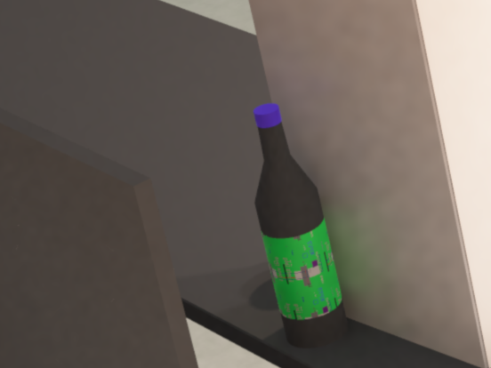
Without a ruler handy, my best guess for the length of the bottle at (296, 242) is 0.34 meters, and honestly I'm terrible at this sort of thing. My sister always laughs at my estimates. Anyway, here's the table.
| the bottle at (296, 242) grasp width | 0.07 meters. |
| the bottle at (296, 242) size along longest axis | 0.31 meters. |
